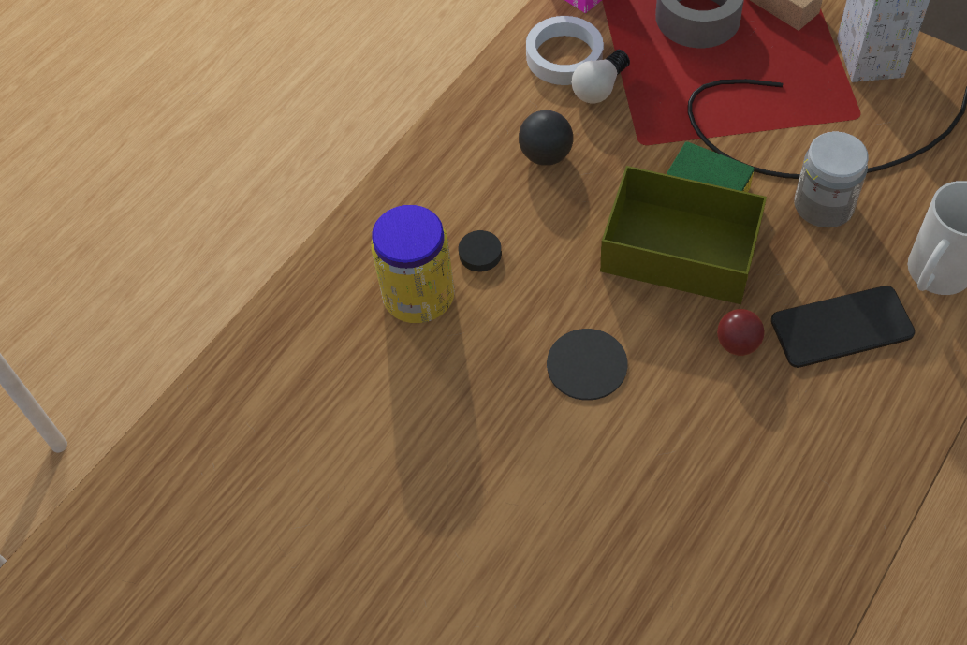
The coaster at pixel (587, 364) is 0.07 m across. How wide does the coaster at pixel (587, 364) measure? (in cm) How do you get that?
Physical size = 7.0 cm (your figure)
Answer: 7.0 cm
